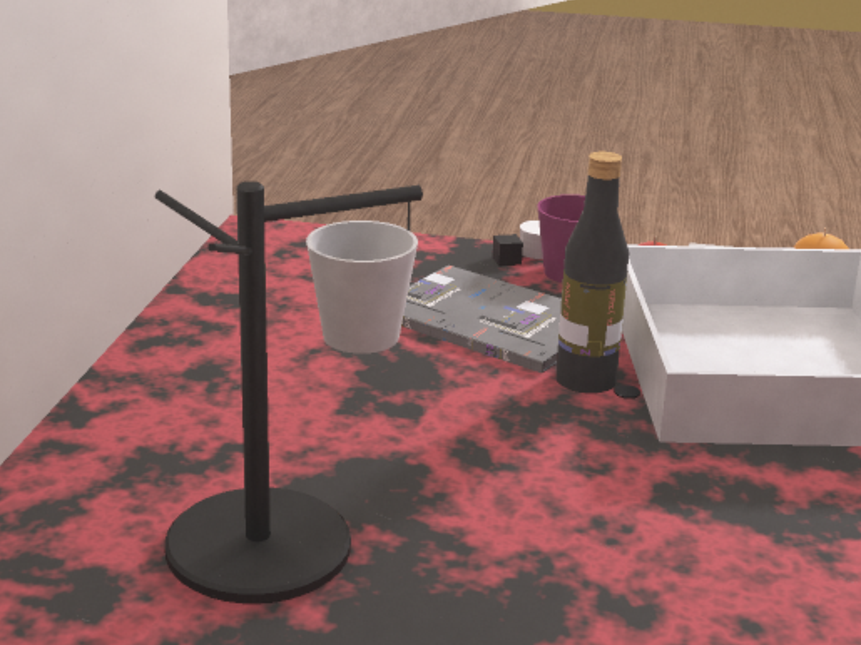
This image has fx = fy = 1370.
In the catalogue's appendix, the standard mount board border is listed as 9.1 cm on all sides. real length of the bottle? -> Approximately 23.7 cm.
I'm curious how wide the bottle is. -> roughly 5.8 cm
